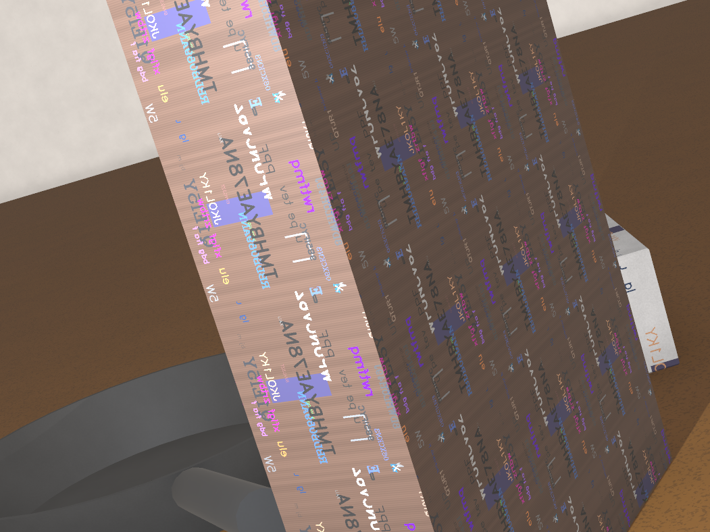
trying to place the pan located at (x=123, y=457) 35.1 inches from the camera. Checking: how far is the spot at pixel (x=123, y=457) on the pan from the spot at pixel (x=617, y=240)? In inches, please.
13.6 inches
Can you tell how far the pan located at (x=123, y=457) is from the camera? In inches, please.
34.5 inches
